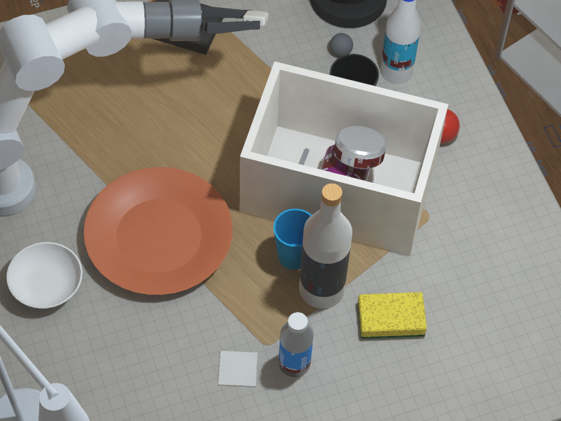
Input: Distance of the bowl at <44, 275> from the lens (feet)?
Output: 8.2 feet
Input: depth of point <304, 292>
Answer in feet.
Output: 8.1 feet
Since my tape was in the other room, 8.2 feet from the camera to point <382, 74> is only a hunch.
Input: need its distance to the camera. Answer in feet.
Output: 9 feet
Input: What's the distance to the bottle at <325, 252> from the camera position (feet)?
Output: 7.6 feet
